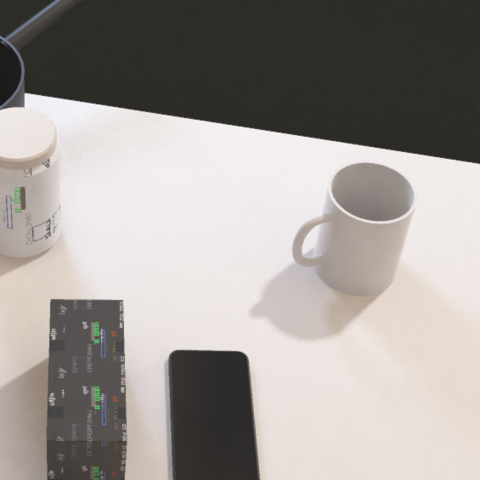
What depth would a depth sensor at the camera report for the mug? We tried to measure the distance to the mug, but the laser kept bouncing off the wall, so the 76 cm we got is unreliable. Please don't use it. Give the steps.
Real size ~ 13.4 cm
Endpoints: (327, 284), (397, 170)
Size in the image = sqrt((397 - 327)**2 + (284 - 170)**2) = 134 px
Focal length ~ 1230 px
Depth = focal length * real size / size in the image = 1230 * 13.4 / 134 = 123.0 cm
